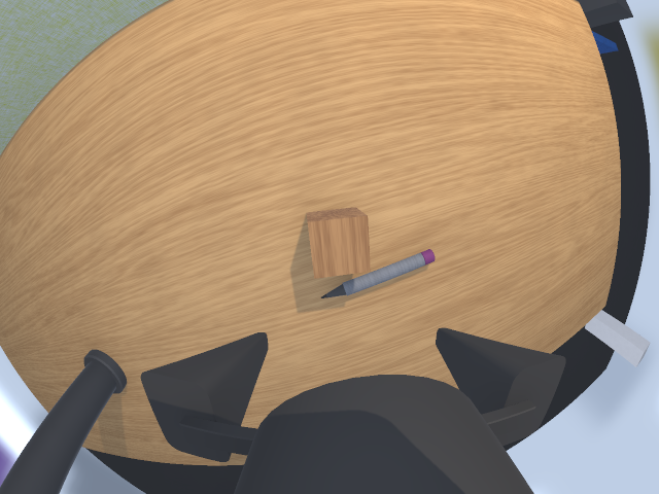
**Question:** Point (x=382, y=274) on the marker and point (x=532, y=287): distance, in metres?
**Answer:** 0.291 metres

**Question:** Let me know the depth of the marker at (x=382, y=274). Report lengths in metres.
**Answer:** 0.28 metres

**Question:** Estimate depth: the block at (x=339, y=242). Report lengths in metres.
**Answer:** 0.224 metres

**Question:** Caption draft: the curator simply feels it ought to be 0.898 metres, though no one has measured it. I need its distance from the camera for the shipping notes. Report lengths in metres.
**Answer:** 0.224 metres

